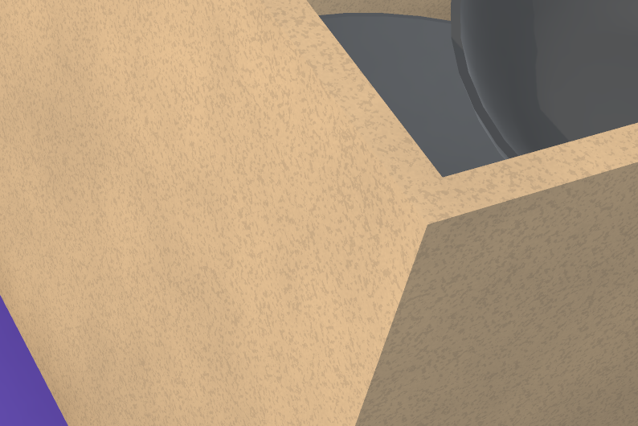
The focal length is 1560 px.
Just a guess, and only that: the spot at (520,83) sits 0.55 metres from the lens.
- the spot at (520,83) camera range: 0.498 metres.
